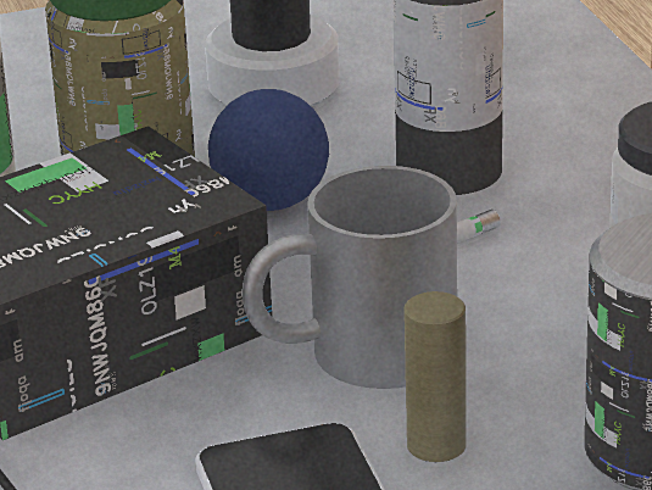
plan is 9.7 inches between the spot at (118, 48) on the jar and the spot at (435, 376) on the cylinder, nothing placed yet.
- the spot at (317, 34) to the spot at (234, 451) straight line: 15.6 inches
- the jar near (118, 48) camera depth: 48.9 inches
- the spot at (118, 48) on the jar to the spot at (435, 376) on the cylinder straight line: 11.3 inches
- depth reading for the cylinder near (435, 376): 42 inches
